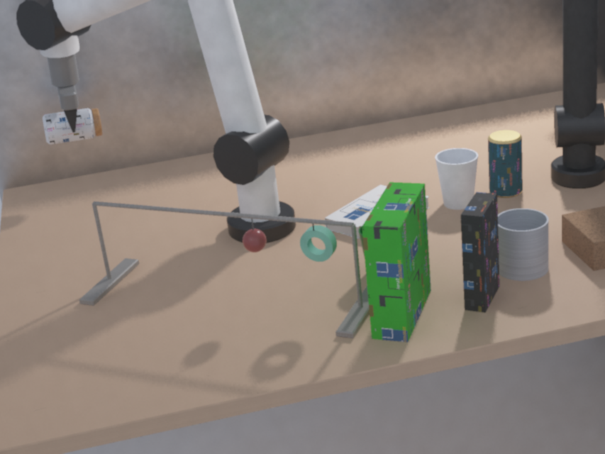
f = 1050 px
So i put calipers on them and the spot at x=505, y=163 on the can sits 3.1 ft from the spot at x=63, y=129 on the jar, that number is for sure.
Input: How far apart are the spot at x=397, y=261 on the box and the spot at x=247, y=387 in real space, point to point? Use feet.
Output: 1 ft
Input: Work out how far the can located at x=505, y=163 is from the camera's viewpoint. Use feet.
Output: 7 ft.
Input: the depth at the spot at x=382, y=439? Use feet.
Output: The depth is 8.8 ft.
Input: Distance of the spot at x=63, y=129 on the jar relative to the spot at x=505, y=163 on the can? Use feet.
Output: It comes to 3.1 ft.
